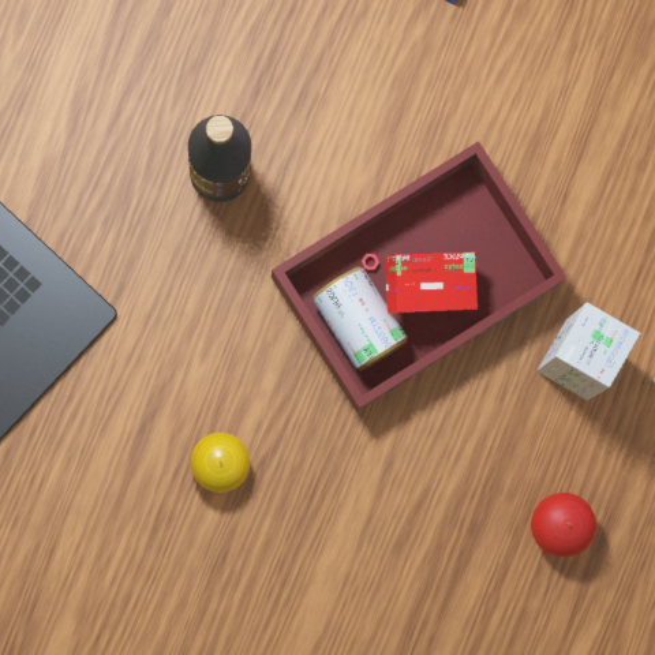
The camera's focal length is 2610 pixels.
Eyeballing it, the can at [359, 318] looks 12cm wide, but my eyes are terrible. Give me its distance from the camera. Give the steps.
Actual span ≈ 7.2 cm
Endpoints: (334, 334), (383, 303)
Span in pixels = √((383 − 334)² + (334 − 303)²) = 58 px
Distance from the camera = focal length × actual span ÷ span in pixels = 2610 × 7.2 ÷ 58 = 324.0 cm
